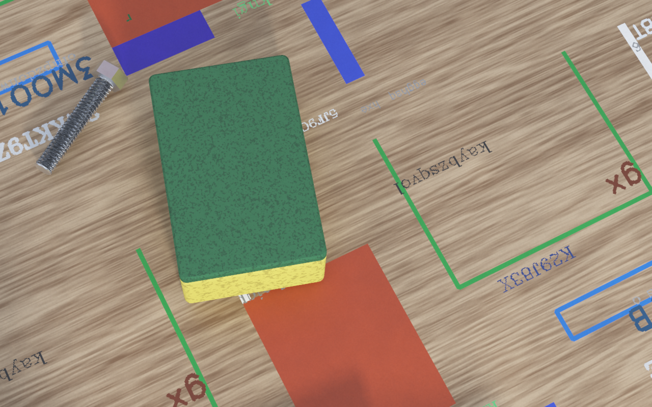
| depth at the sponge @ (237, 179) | 62.2cm |
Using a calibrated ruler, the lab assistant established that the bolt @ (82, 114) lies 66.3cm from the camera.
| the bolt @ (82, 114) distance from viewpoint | 66.3cm |
